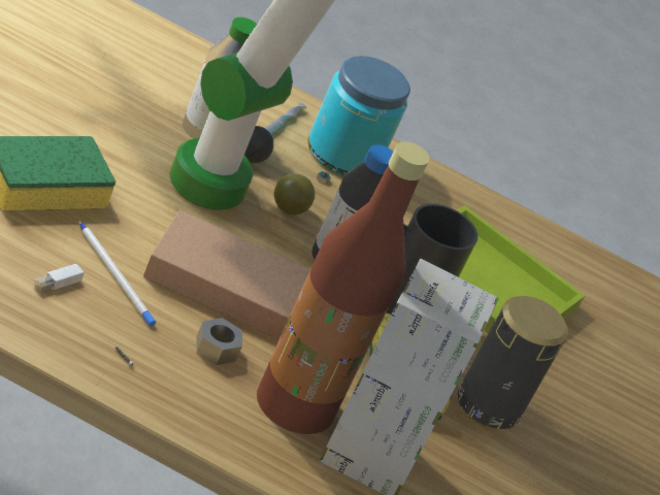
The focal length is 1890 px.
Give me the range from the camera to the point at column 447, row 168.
2.1 m.
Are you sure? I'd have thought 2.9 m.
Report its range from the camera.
2.1 m.
